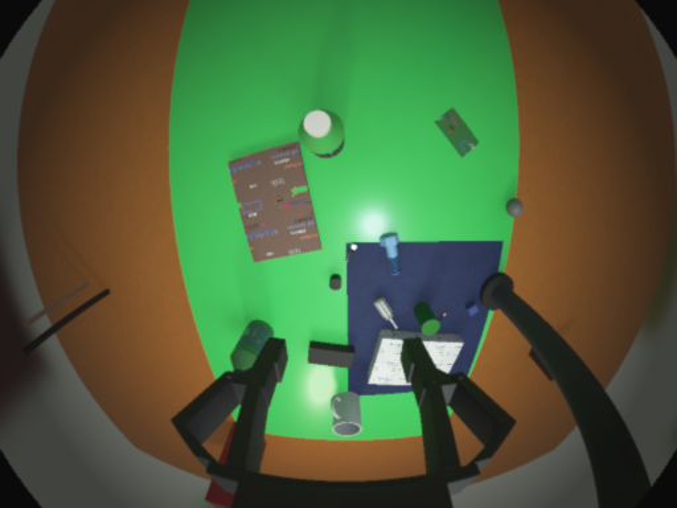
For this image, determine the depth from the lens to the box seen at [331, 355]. About 500 millimeters
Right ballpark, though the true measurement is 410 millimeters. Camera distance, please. 410 millimeters
